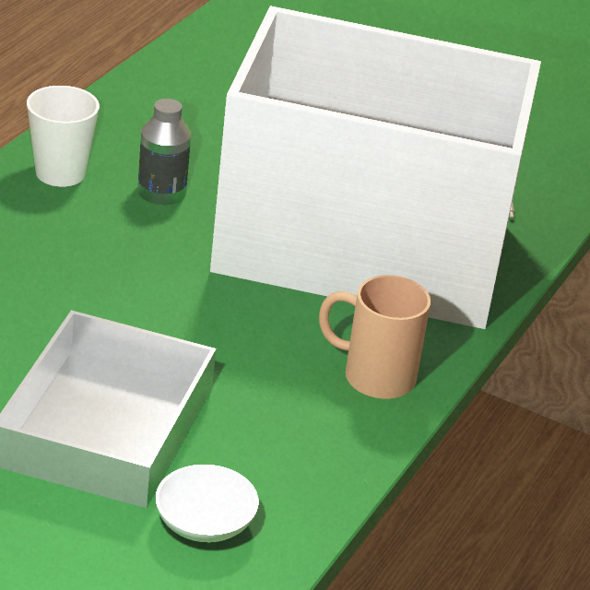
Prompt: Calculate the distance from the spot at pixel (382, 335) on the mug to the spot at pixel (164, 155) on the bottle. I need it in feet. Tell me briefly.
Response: About 1.3 feet, straight-line.

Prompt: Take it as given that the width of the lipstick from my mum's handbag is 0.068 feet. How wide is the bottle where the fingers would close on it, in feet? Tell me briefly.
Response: 0.2 feet

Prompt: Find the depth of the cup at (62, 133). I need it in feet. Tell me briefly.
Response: 6.7 feet, roughly.

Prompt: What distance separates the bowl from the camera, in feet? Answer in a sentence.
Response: The camera is 5.6 feet from the bowl.

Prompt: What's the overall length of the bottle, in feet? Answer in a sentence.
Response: My estimate is 0.4 feet.

